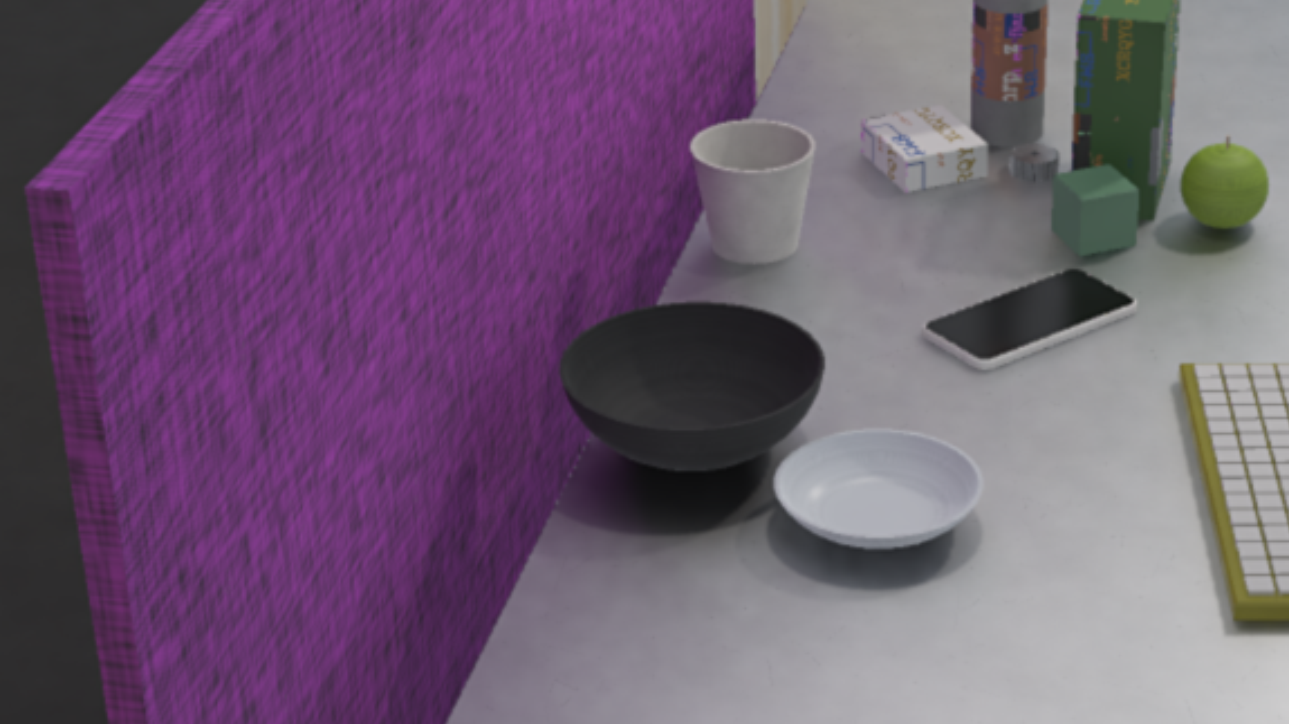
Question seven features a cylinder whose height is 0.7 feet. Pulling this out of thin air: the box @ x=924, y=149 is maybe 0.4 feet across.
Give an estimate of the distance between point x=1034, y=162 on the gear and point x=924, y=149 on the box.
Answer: Approx. 0.3 feet
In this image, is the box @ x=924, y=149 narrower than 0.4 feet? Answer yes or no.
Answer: Yes
